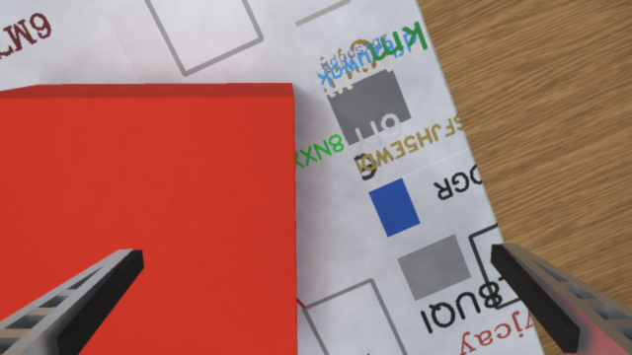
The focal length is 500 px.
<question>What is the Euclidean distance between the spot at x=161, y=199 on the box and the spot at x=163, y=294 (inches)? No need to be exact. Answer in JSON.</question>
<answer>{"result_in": 2}</answer>
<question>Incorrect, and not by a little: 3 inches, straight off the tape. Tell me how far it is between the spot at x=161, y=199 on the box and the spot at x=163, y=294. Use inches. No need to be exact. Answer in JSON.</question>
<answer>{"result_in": 3}</answer>
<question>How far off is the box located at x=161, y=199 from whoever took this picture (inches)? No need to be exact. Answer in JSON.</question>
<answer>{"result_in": 14}</answer>
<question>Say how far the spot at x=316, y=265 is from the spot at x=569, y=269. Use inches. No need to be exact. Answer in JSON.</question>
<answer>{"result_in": 48}</answer>
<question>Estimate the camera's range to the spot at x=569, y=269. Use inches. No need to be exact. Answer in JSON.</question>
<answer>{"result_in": 57}</answer>
